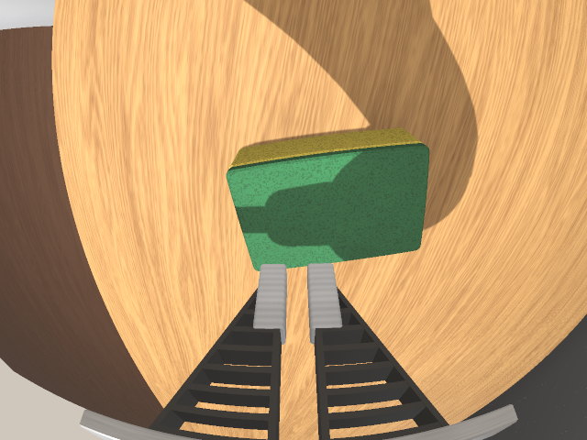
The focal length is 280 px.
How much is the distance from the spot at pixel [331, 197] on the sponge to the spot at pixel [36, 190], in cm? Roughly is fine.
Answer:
136 cm
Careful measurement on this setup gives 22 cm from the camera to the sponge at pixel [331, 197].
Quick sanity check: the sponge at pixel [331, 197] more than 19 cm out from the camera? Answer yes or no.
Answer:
yes
